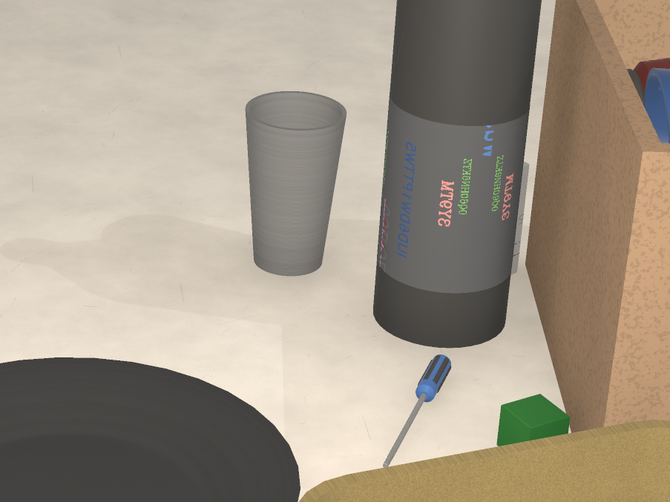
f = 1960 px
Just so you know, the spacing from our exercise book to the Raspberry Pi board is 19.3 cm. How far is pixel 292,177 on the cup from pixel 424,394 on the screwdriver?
19 cm.
